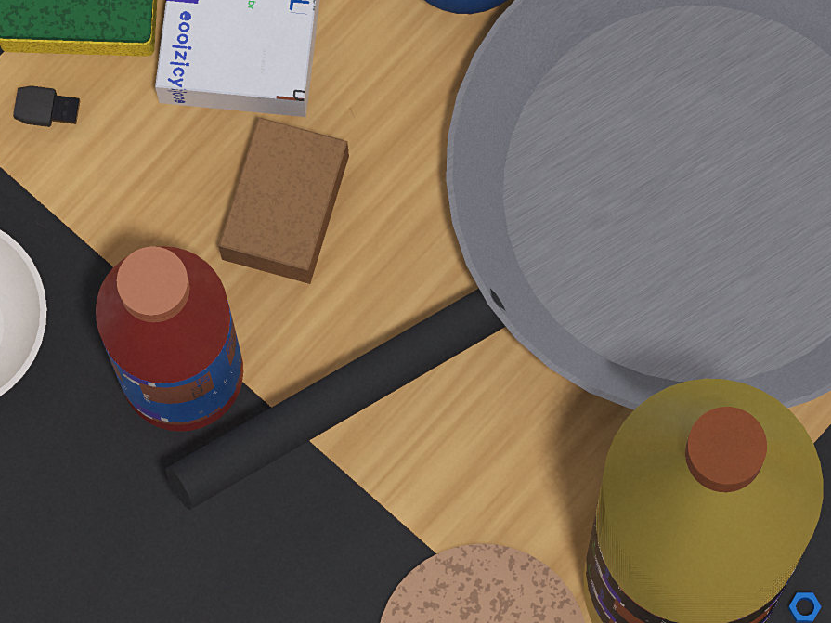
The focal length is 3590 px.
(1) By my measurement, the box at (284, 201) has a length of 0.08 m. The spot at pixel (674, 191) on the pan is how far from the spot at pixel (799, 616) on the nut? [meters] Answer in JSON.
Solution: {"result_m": 0.24}
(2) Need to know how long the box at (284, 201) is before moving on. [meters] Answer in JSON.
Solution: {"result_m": 0.08}
